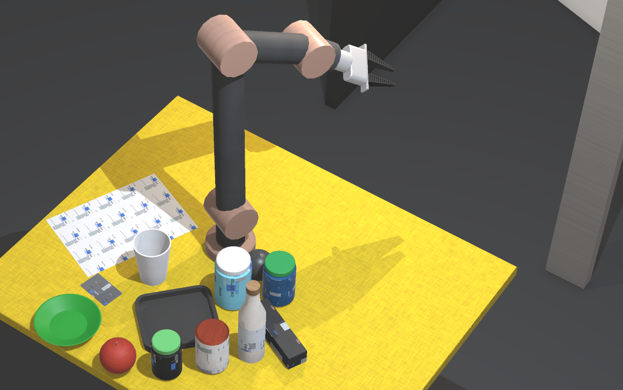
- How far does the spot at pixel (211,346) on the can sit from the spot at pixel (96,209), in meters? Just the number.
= 0.58
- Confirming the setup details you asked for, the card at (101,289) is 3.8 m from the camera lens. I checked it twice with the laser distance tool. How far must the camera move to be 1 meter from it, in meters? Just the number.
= 2.8
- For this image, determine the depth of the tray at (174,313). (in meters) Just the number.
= 3.76
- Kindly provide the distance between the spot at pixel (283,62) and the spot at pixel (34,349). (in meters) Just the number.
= 1.67
